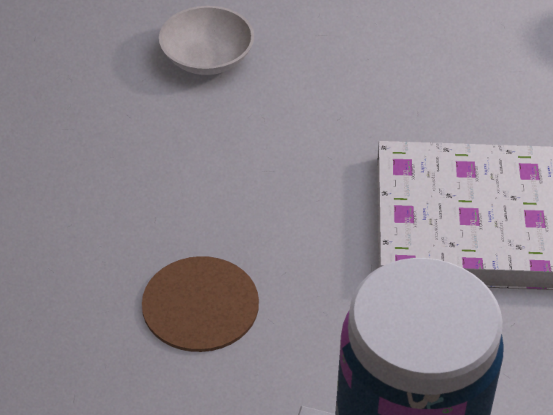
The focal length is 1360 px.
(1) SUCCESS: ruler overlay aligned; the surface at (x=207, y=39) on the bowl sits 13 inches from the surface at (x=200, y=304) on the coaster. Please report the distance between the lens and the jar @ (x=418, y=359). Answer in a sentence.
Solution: The jar @ (x=418, y=359) is at a depth of 23.5 inches.
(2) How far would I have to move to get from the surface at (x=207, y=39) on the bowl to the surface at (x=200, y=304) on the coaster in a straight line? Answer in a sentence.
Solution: Measured in 3D, the distance from the surface at (x=207, y=39) on the bowl to the surface at (x=200, y=304) on the coaster is 13 inches.
